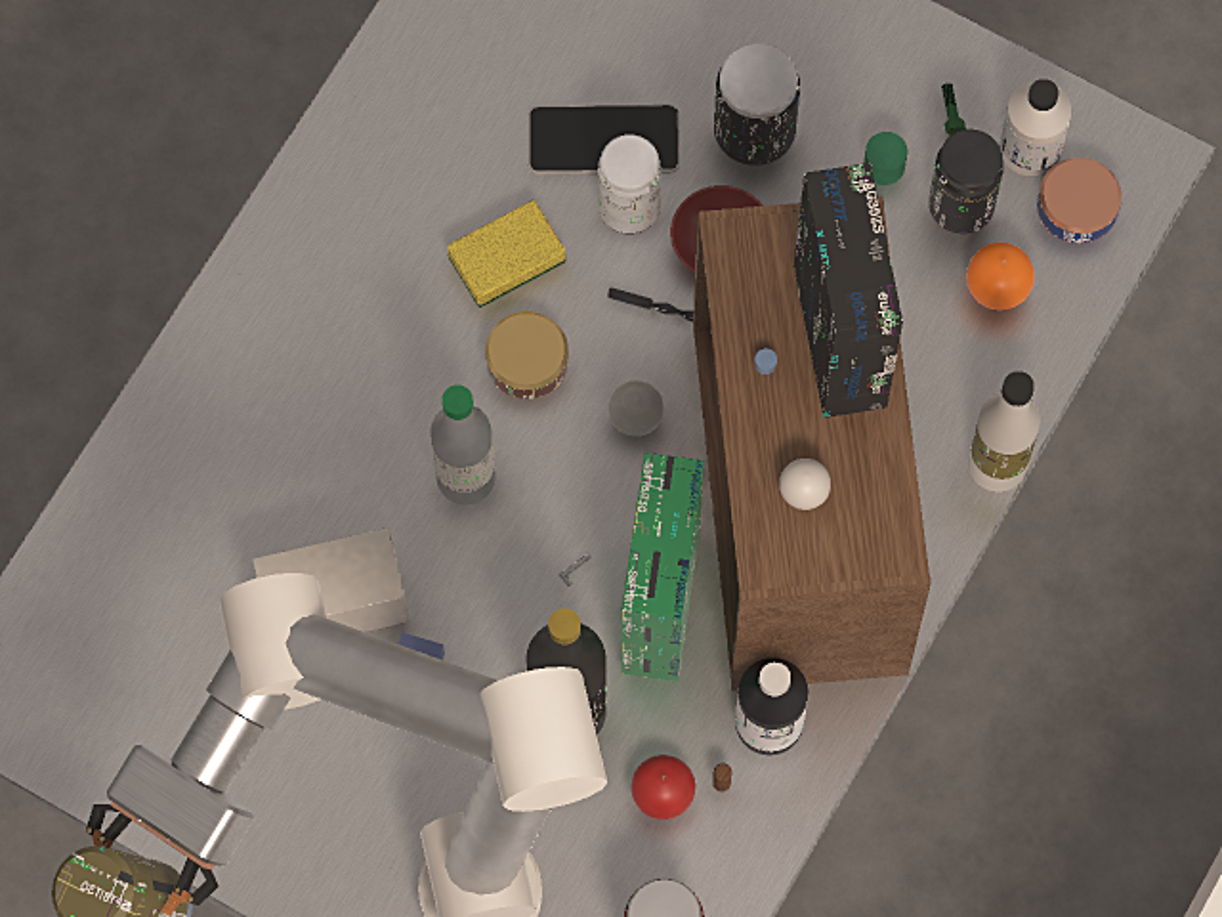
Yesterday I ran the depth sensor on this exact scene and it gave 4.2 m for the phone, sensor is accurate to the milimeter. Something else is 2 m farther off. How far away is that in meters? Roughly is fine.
6.2

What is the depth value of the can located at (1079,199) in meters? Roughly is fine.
4.1

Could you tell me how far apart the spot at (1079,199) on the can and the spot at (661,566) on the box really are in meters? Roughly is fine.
0.7

